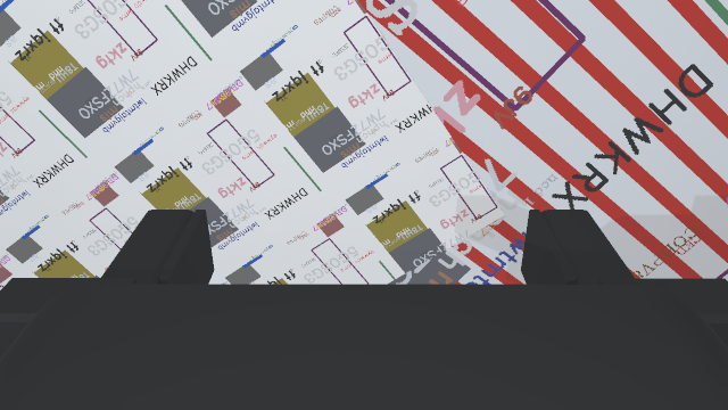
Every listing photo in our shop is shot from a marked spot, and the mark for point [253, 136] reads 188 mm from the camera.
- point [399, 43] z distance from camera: 175 mm.
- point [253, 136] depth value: 188 mm.
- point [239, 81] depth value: 180 mm.
